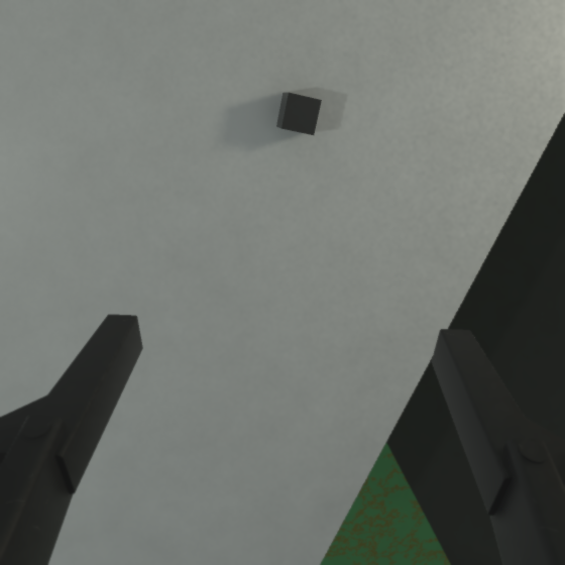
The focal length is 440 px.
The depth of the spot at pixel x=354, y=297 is 0.388 m.
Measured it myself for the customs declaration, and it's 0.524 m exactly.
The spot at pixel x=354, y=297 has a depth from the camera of 0.524 m.
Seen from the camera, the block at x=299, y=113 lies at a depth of 0.405 m.
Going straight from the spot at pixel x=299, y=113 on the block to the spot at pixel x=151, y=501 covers 0.522 m.
